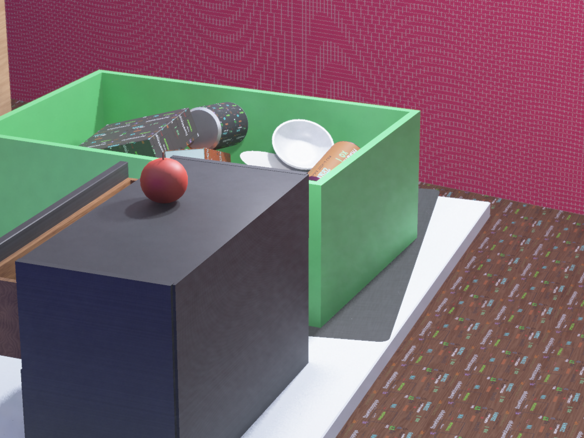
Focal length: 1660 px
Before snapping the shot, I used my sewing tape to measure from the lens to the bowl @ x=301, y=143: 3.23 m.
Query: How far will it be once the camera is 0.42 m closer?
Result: 2.81 m.
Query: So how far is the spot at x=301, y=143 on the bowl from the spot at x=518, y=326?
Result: About 2.23 m.
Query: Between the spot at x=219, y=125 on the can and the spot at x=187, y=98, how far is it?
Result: About 0.23 m.
